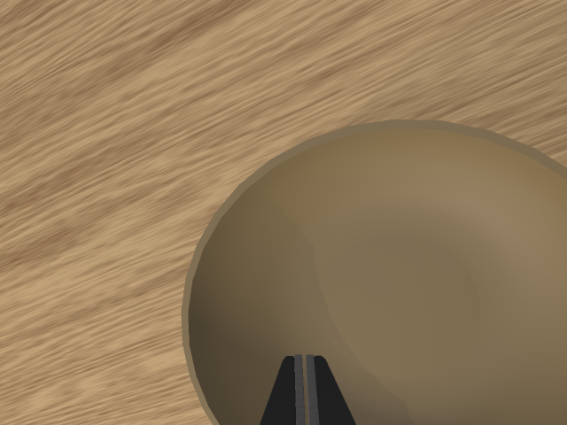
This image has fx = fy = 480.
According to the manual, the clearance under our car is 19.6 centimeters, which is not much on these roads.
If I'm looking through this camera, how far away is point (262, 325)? 22.4 centimeters
